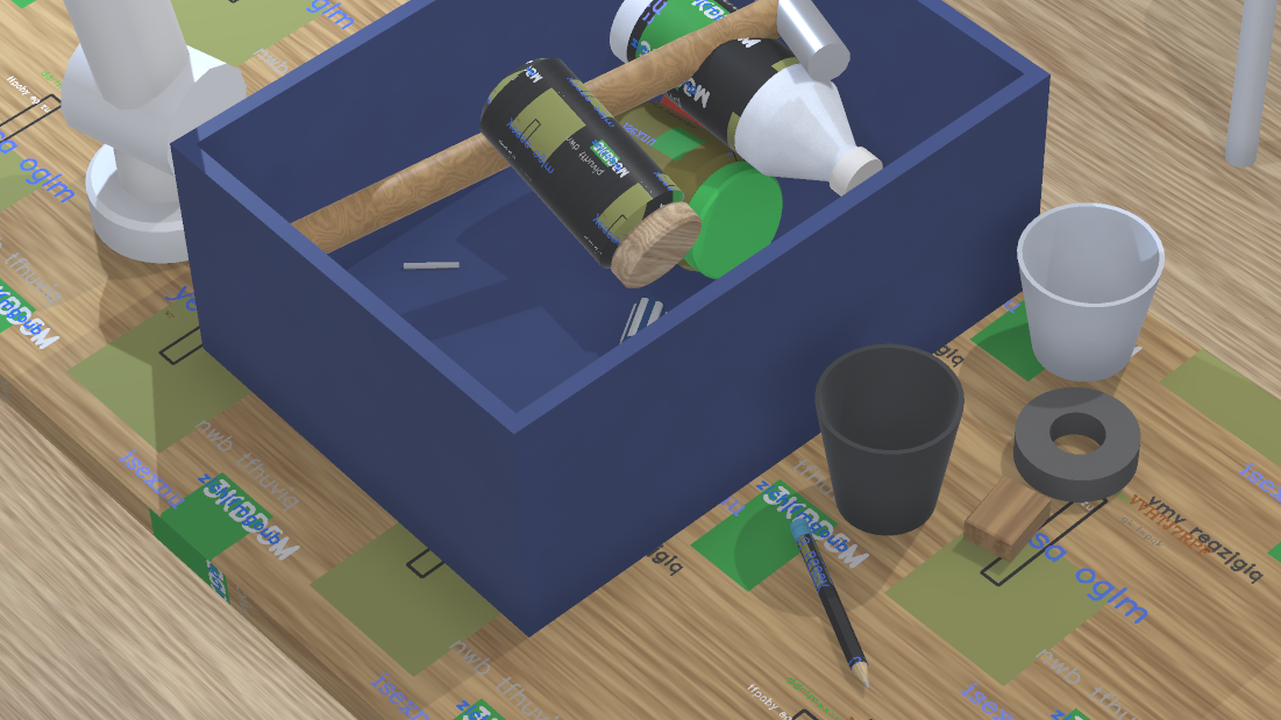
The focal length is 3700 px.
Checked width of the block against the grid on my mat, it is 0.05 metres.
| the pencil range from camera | 2.3 metres |
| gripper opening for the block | 0.05 metres |
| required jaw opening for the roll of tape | 0.08 metres |
